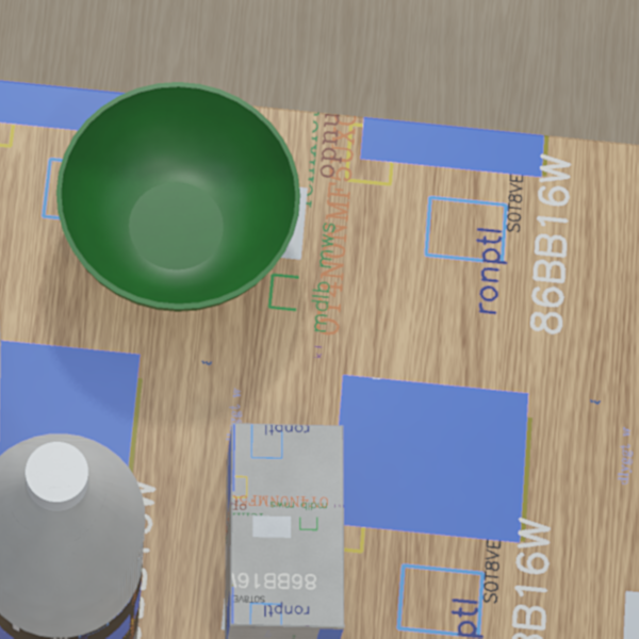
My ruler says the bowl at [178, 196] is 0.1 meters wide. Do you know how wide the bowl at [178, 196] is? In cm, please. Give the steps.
Physical size ≈ 10.0 cm (your figure)
So the width is 10.0 cm.
